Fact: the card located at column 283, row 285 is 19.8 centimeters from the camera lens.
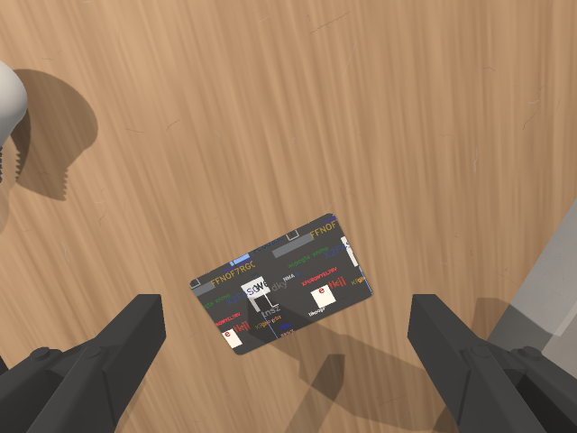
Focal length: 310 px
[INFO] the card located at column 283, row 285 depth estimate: 19.8 centimeters
